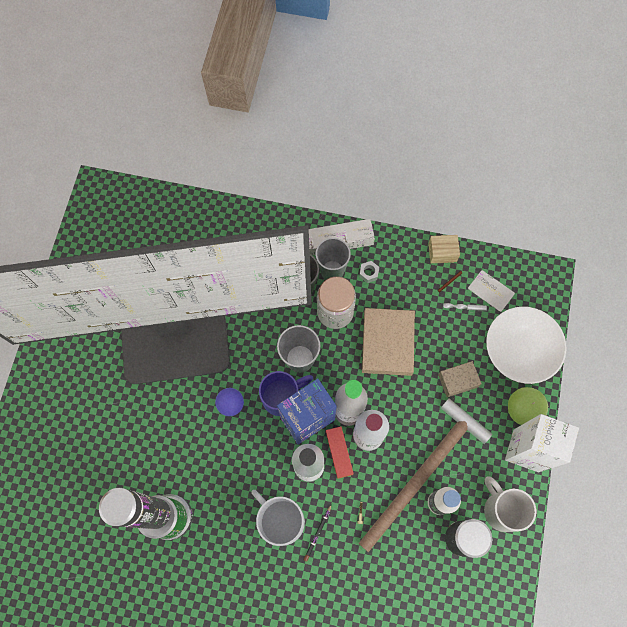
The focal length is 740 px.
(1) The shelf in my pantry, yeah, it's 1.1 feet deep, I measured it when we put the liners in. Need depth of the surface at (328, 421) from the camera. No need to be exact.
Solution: The depth is 5 feet.
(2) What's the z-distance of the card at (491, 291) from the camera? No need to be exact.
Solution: Roughly 5 feet.
